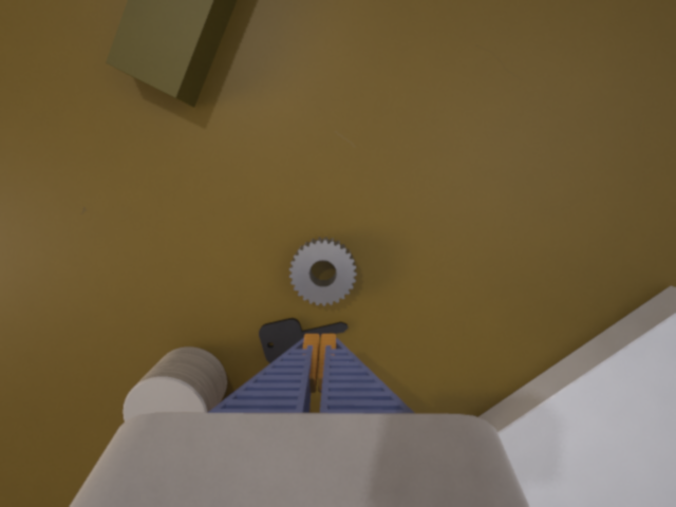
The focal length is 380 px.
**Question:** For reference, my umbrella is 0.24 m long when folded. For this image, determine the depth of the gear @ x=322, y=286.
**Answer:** 0.206 m

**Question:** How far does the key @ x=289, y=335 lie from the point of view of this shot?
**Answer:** 0.222 m

